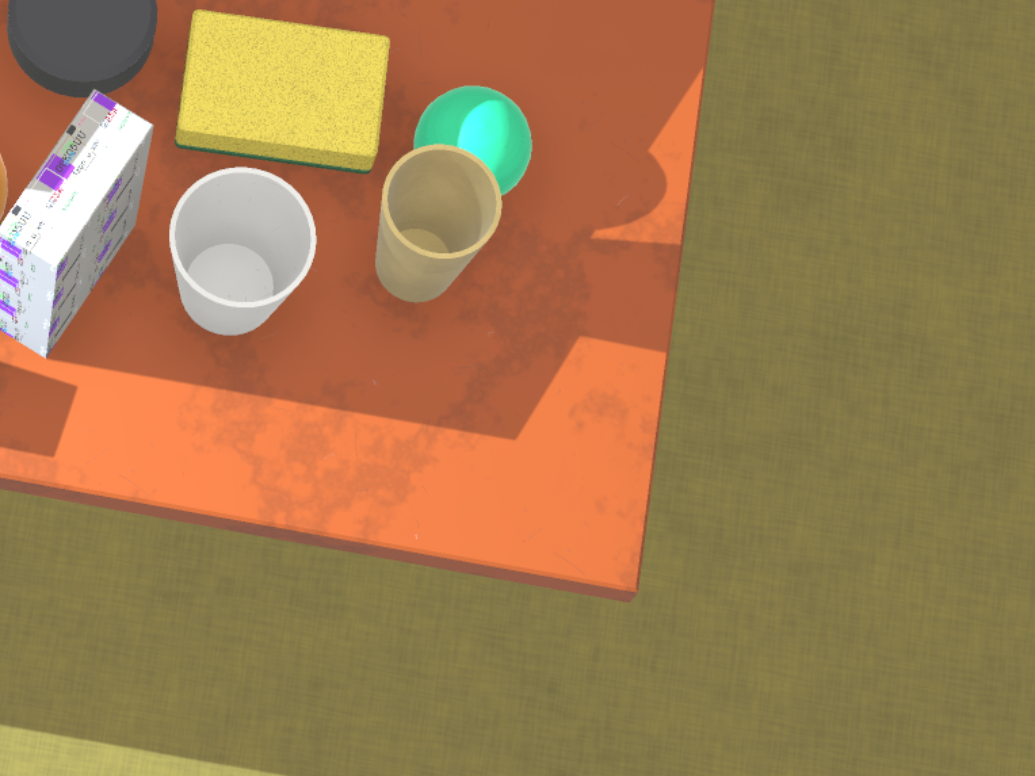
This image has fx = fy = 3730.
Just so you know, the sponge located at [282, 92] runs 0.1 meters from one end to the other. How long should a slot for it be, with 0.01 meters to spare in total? 0.11 meters
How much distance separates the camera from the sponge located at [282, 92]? 1.86 meters
